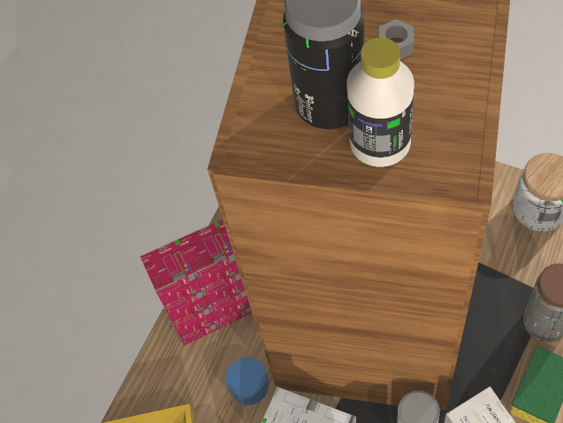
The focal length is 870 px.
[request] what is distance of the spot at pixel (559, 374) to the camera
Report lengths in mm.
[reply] Around 1192mm
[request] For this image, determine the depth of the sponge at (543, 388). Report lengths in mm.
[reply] Around 1185mm
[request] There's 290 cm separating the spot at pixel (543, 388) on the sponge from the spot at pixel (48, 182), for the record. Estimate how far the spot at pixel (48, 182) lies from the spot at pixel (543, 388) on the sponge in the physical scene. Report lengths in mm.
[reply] 2900mm
